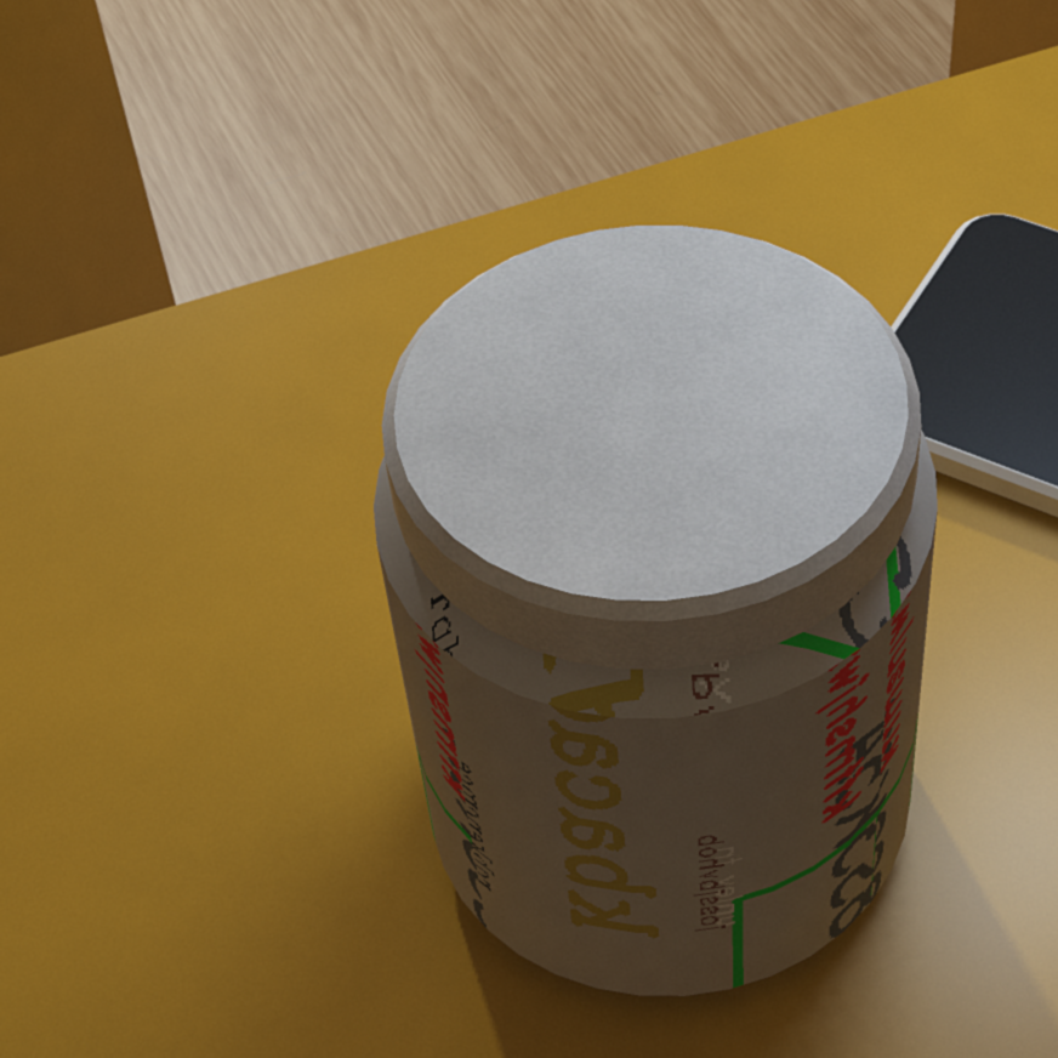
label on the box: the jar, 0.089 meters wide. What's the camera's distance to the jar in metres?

0.34

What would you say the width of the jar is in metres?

0.089

